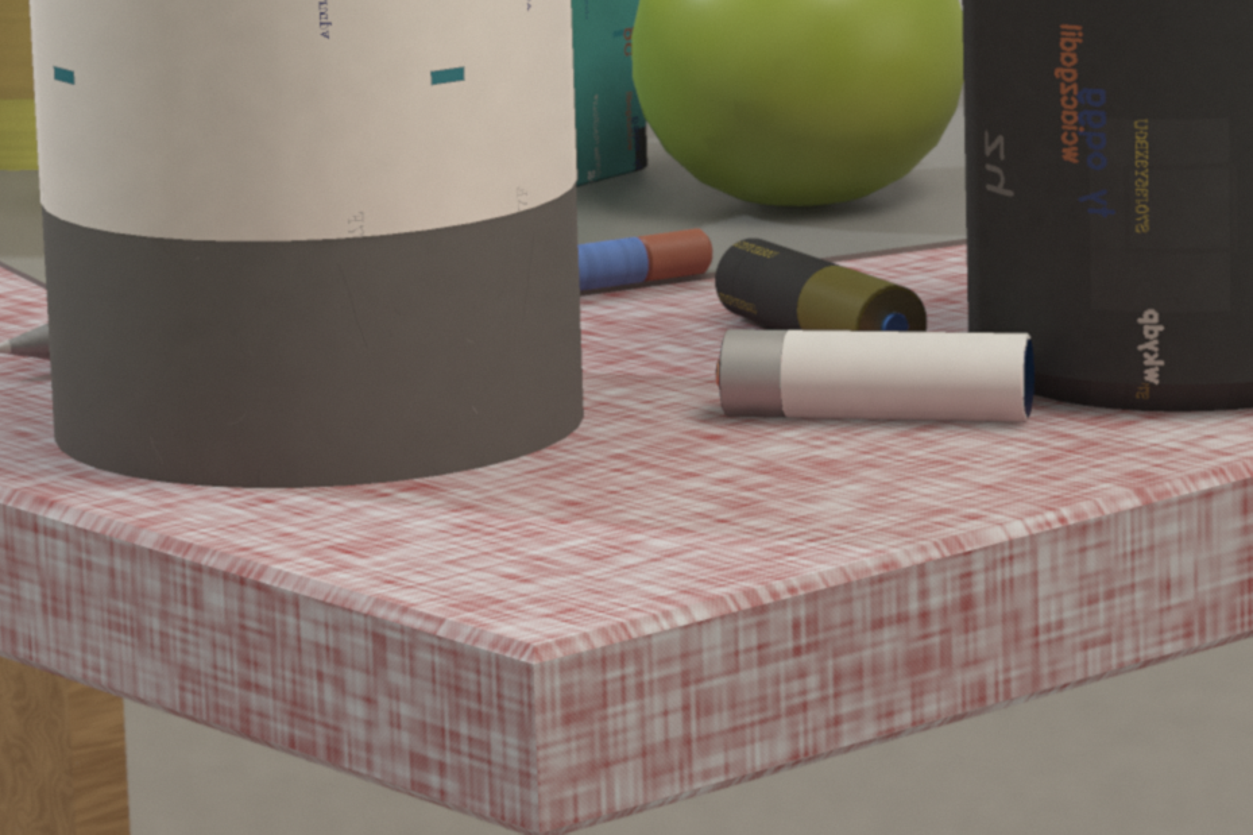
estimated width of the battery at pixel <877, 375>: 1.4 cm
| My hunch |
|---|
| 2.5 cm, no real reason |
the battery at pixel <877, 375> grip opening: 1.4 cm
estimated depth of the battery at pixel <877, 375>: 87.6 cm
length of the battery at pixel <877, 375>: 5.2 cm
